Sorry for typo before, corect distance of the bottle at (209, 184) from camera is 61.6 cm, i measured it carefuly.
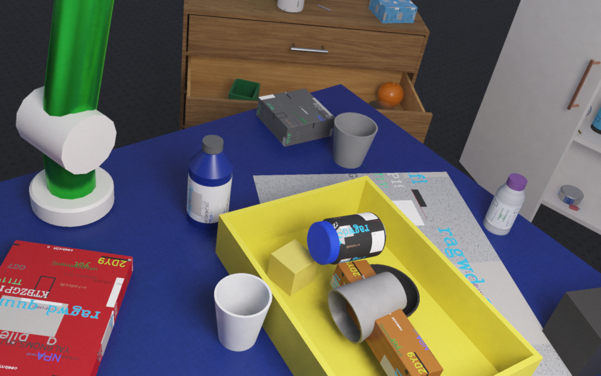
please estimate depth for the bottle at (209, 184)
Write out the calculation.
Distance from the camera = 61.6 cm (given)
Answer: 61.6 cm
